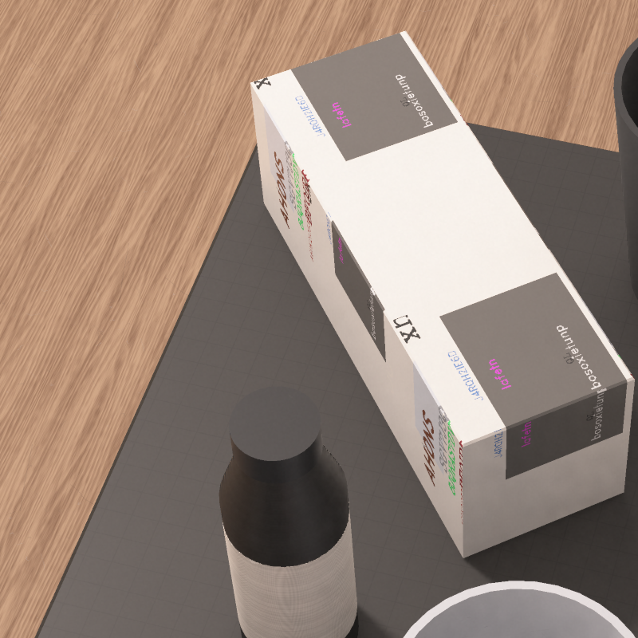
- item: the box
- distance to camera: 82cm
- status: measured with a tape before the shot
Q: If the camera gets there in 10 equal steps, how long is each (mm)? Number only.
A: 82
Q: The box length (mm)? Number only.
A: 214
